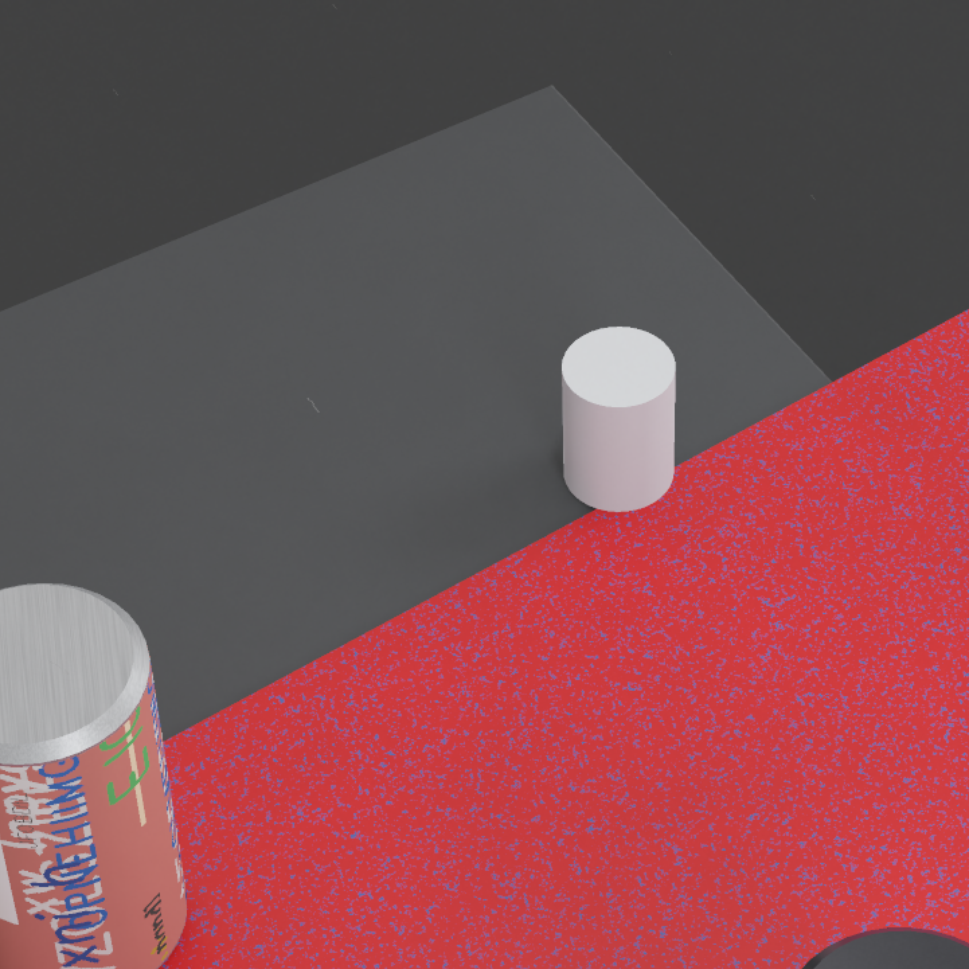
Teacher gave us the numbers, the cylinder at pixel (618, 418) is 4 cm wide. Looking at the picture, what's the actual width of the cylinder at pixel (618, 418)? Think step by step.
True size ≈ 4.0 cm (your figure)
No estimate is needed, so the answer is 4.0 cm.
